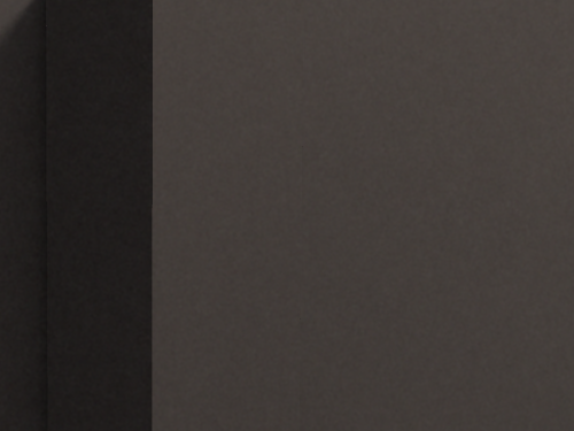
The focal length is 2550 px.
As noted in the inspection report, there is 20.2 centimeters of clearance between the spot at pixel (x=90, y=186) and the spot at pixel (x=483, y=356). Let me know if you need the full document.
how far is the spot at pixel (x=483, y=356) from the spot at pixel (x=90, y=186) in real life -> 20.2 centimeters
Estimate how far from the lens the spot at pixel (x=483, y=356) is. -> Approximately 66.7 centimeters
